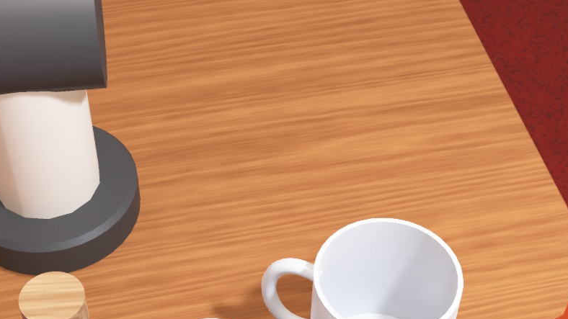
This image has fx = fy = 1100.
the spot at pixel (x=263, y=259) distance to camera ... 80.9 cm
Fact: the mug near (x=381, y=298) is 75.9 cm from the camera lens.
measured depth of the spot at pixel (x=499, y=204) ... 85 cm
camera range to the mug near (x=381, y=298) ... 75.9 cm
